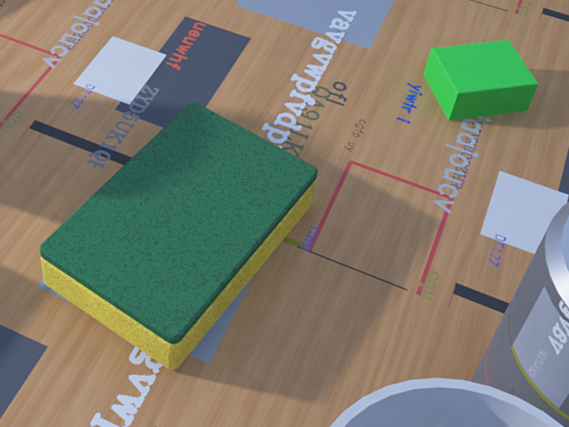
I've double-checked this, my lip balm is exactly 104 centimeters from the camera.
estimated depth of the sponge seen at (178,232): 40 centimeters
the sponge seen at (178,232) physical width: 8 centimeters
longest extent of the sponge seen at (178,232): 12 centimeters
